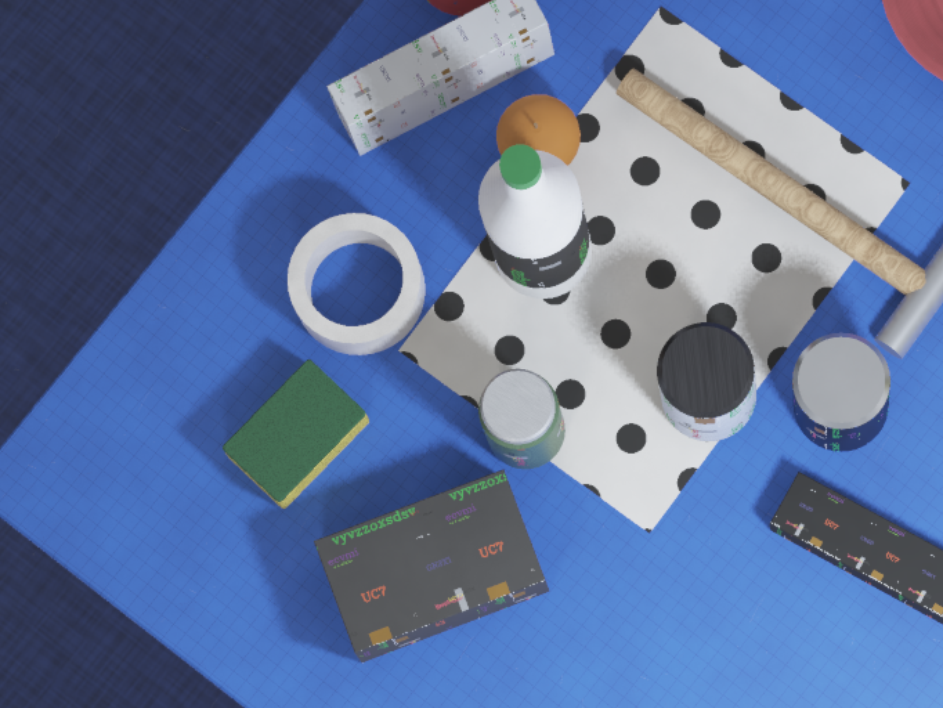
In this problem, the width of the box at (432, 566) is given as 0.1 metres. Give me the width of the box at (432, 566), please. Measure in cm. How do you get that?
True size ~ 10.0 cm (from the question)
There's nothing to calculate: the width is 10.0 cm.
